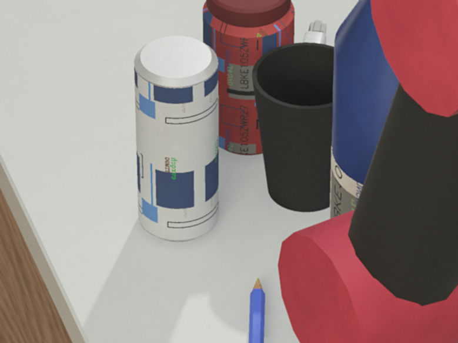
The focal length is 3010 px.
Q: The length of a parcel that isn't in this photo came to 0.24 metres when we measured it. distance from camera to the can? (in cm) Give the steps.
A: Physical size: about 13.9 cm
Endpoints: (175, 36), (177, 241)
Apparent size = sqrt((177 - 175)^2 + (241 - 36)^2) = 205 px
Distance from the camera = focal length * physical size / apparent size = 3010 * 13.9 / 205 = 204.1 cm
